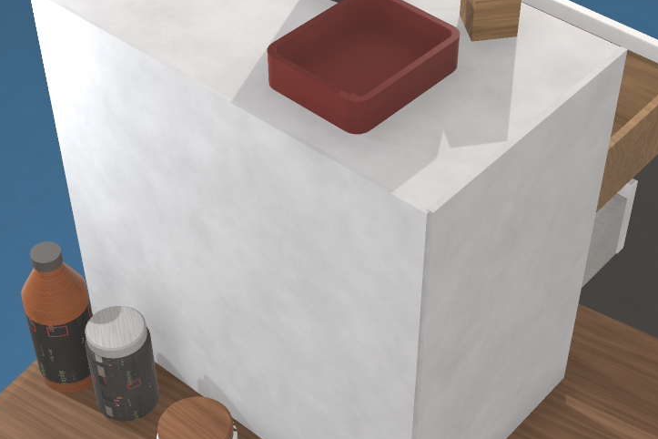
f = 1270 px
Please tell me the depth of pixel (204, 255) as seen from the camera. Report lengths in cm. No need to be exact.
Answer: about 118 centimetres
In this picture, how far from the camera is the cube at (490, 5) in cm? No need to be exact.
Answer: about 105 centimetres
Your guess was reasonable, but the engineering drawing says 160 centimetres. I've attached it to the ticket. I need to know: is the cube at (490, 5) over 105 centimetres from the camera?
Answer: yes
